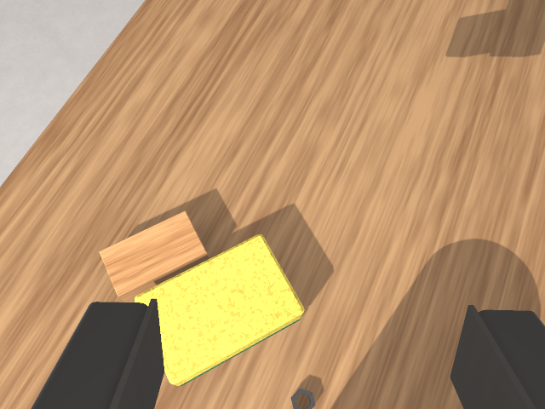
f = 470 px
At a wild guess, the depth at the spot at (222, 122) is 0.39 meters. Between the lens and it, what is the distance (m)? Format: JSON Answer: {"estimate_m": 0.363}
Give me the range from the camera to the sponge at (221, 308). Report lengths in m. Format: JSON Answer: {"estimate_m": 0.279}
